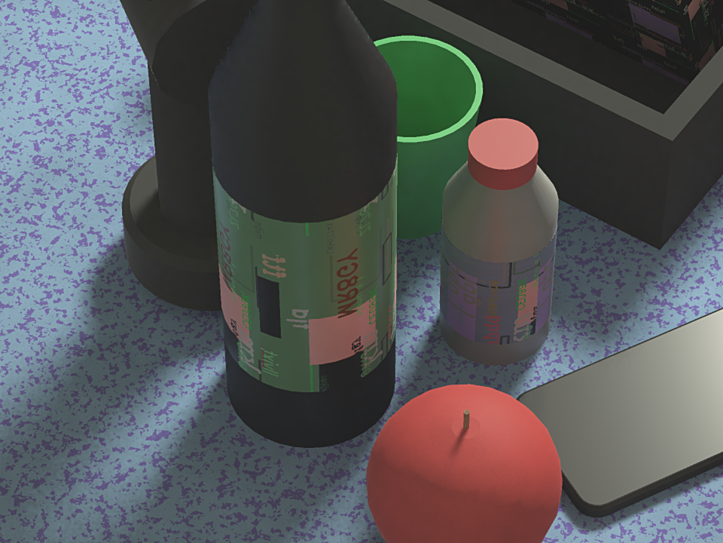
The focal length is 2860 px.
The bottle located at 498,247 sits 1.24 meters from the camera.
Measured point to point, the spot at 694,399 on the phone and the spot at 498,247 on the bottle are 0.12 meters apart.
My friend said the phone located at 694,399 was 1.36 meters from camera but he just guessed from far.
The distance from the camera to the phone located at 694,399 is 1.28 meters.
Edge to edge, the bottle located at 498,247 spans 0.05 meters.
